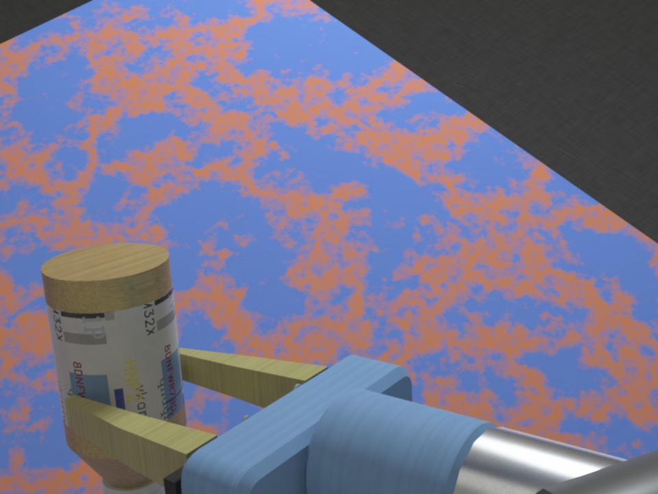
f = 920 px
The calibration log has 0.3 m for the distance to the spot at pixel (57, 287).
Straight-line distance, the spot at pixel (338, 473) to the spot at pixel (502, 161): 0.37 m.
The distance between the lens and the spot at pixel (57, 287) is 0.3 m.
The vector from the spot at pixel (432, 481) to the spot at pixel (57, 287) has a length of 0.14 m.
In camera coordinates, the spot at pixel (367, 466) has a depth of 0.25 m.
